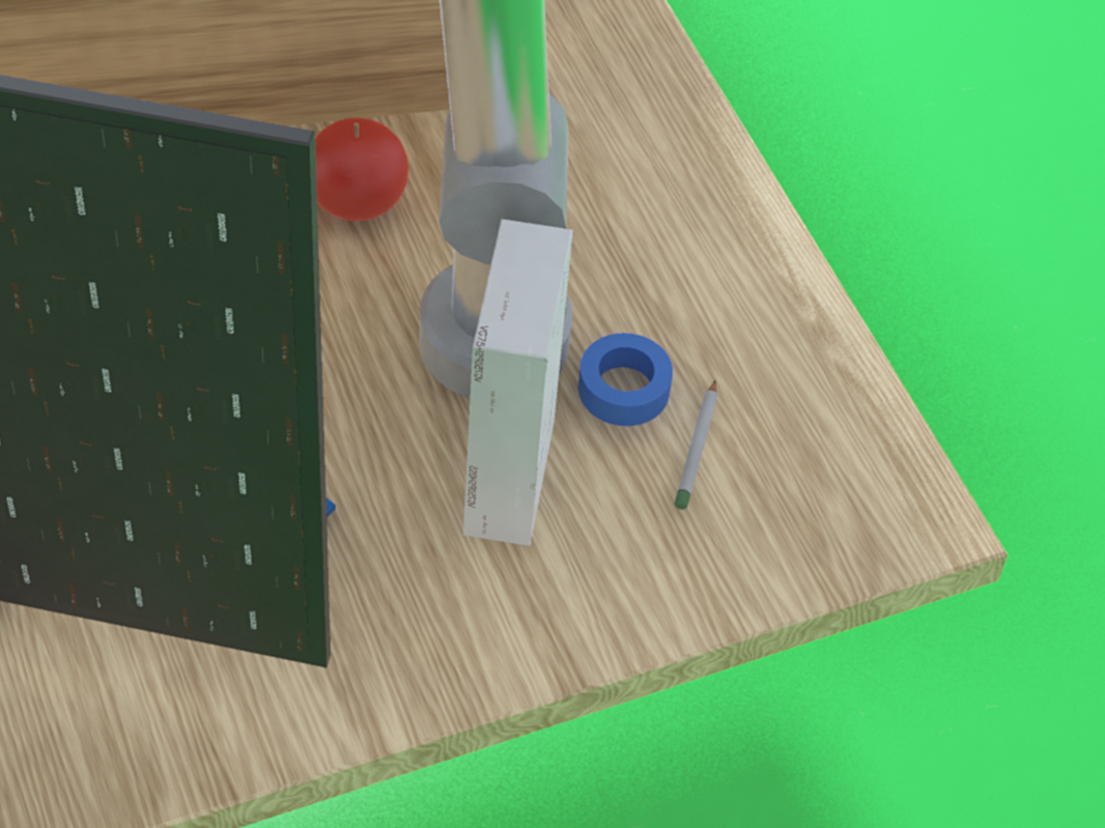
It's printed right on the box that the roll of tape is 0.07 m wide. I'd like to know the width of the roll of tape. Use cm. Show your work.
True size ≈ 7.0 cm (given)
Answer: 7.0 cm
